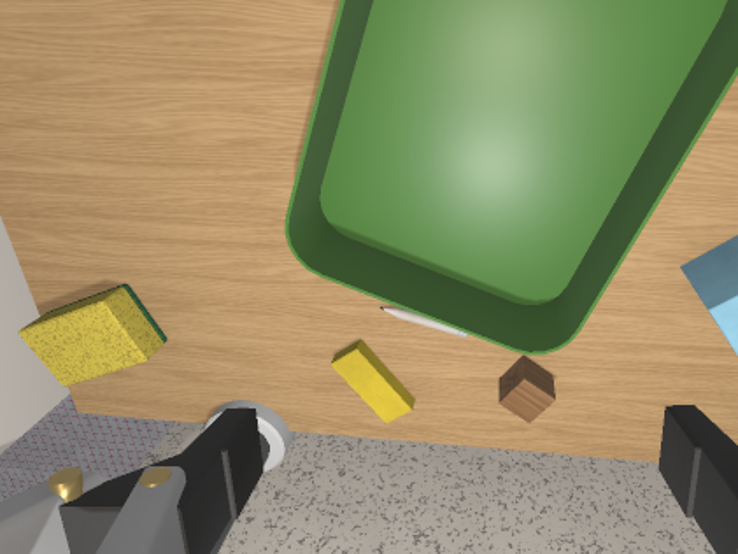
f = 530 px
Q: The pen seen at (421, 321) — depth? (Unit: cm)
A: Approx. 48.7 centimeters.
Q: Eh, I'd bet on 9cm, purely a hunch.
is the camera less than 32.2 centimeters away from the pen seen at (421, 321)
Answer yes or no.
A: No.
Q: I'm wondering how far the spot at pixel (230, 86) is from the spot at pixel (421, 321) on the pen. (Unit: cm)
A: Approx. 25.4 centimeters.
